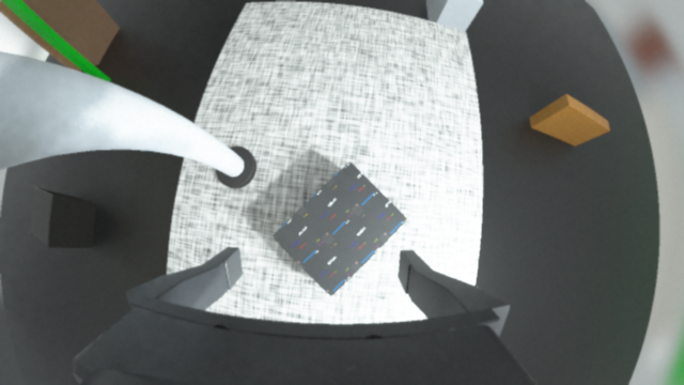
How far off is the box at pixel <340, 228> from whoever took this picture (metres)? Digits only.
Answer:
0.406
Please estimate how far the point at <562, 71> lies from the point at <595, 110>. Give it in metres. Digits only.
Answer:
0.547
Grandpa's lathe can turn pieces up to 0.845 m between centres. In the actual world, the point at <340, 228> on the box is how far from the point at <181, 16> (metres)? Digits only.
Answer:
2.113
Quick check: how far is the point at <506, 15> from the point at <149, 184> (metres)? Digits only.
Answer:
3.009
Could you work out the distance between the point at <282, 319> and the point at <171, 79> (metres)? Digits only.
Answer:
1.567
